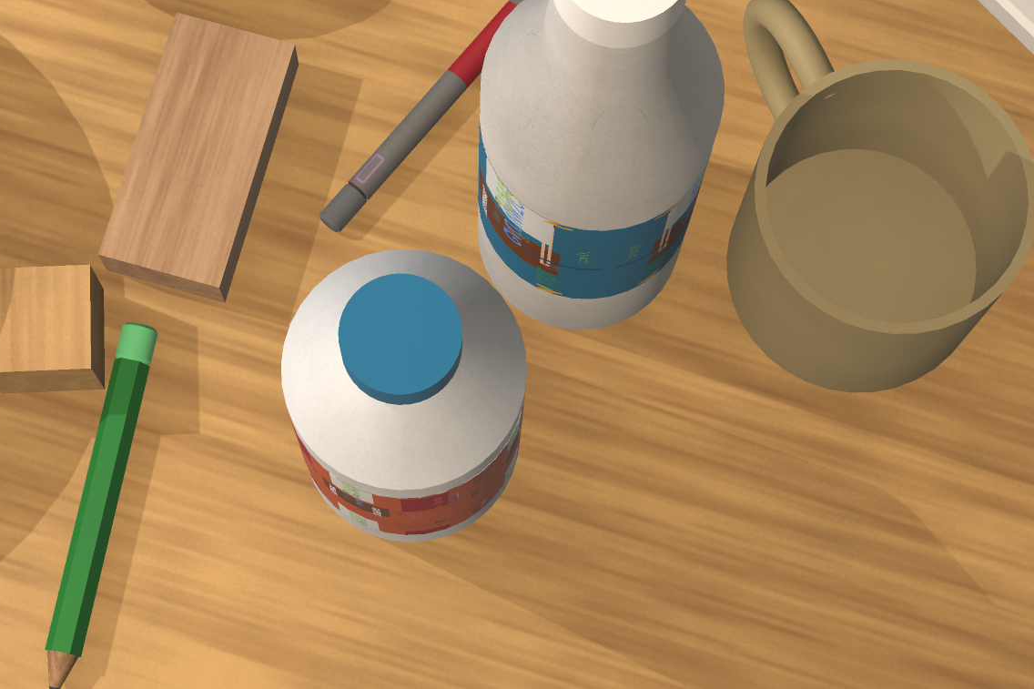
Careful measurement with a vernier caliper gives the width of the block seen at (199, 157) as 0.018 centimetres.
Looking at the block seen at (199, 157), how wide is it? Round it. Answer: That 0.018 centimetres doesn't fit this picture. I'd estimate 4 centimetres.
